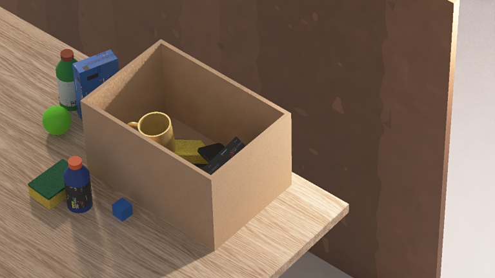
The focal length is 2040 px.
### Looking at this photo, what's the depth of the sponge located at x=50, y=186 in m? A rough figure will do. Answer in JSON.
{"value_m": 4.5}

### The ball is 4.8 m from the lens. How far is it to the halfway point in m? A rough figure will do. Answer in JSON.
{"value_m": 2.4}

